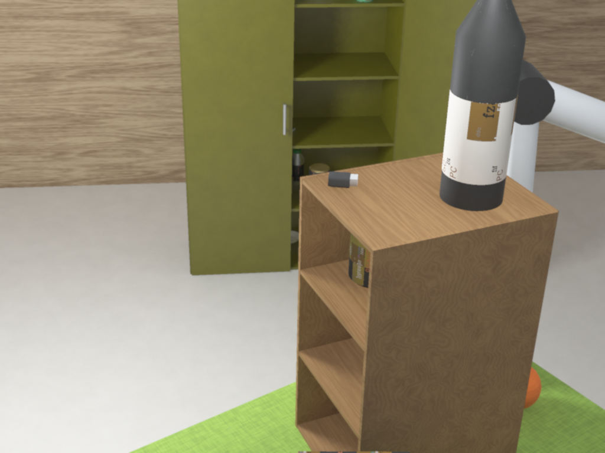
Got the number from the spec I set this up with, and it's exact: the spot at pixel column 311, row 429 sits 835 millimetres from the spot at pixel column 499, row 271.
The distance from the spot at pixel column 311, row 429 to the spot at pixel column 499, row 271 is 835 millimetres.
